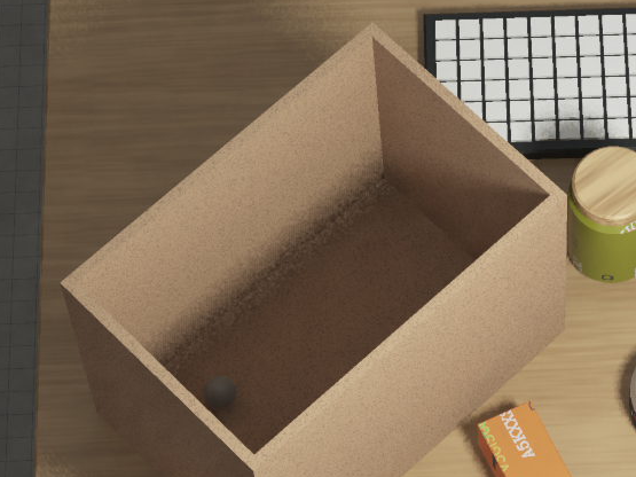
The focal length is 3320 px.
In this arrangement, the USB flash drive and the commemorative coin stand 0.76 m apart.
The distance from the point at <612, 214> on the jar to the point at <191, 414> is 0.37 m.
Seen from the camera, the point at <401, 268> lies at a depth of 2.56 m.
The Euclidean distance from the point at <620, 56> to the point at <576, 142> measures 0.08 m.
